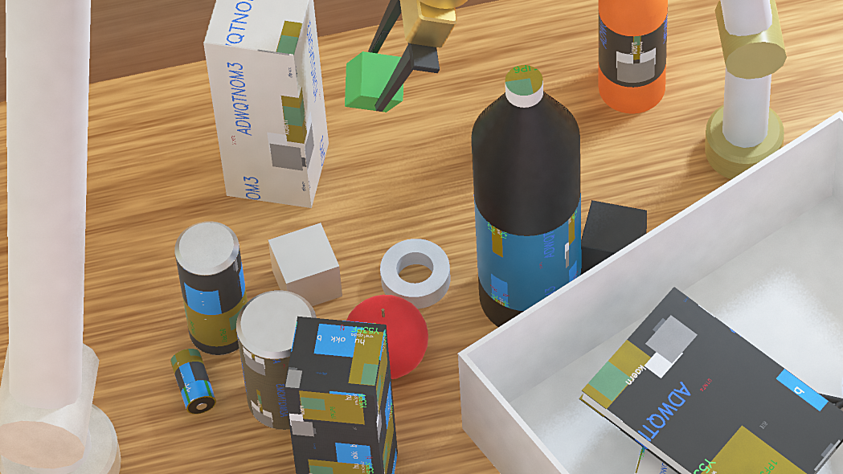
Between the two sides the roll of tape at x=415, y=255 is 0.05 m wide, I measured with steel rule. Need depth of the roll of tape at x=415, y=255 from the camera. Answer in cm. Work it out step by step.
Physical size = 5.0 cm (your figure)
Opposite edges: (381, 273), (449, 273)
Size in pixels = 449 - 381 = 68 px
Focal length: about 3610 px
Depth = focal length * physical size / size in pixels = 3610 * 5.0 / 68 = 265.4 cm
